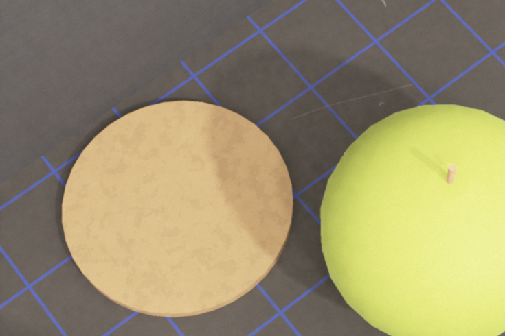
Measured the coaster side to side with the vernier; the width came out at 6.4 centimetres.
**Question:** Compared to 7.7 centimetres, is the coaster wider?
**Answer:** nope

